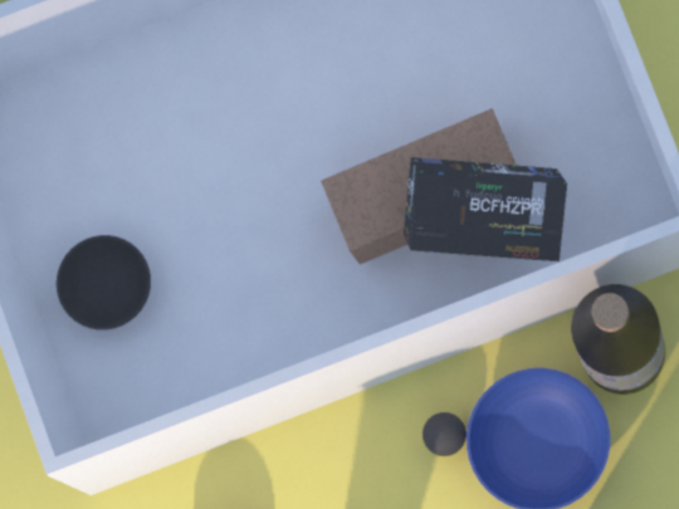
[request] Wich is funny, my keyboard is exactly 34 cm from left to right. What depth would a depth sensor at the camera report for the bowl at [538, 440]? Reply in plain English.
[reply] Somewhere near 355 cm.
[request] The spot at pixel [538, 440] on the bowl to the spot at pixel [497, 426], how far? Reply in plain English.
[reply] I'd say 4 cm.
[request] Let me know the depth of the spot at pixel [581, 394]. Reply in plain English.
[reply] I'd say 353 cm.
